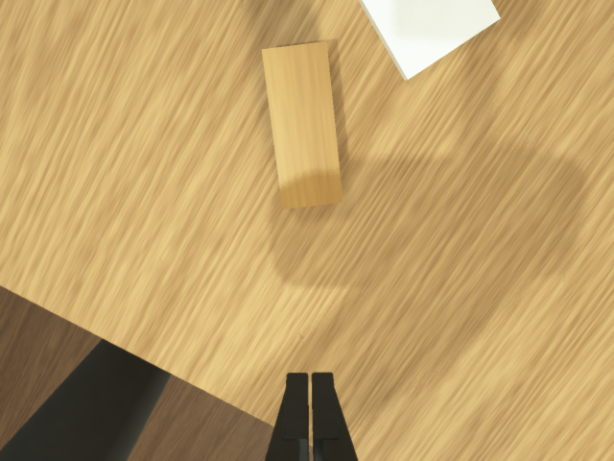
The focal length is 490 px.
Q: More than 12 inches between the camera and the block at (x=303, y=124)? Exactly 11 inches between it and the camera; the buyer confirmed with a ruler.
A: Nope.
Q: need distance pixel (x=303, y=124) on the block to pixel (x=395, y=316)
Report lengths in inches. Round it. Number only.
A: 6
